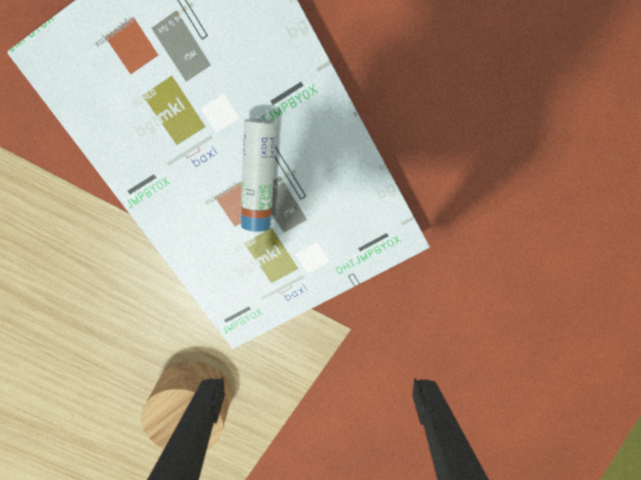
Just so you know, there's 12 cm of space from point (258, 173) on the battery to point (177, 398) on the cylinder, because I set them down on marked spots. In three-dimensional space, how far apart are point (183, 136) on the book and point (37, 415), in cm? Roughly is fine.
19 cm
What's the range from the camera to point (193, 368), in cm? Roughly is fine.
23 cm
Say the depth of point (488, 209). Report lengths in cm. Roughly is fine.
21 cm
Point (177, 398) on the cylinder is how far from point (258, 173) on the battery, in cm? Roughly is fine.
12 cm
